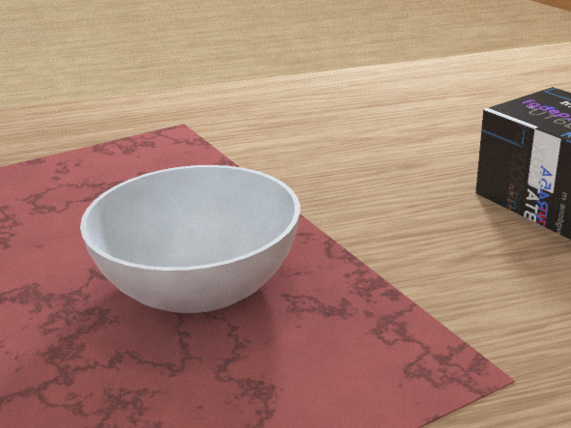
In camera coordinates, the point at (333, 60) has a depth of 293 cm.
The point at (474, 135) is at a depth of 68 cm.
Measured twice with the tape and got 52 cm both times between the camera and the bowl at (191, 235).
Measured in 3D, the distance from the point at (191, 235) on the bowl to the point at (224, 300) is 10 cm.
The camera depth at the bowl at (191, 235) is 52 cm.
